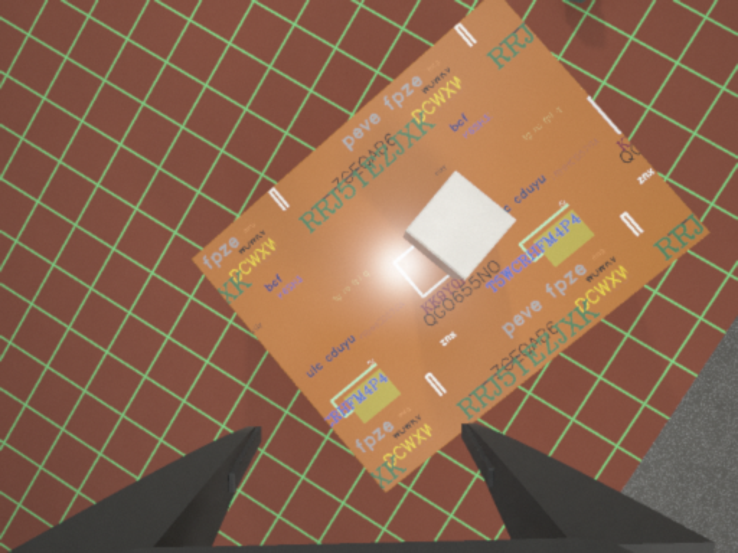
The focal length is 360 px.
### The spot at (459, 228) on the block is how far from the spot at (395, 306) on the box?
6.6 cm.

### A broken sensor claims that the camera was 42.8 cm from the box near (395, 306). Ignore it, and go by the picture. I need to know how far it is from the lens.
22.1 cm.

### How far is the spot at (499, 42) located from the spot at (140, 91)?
30.5 cm.

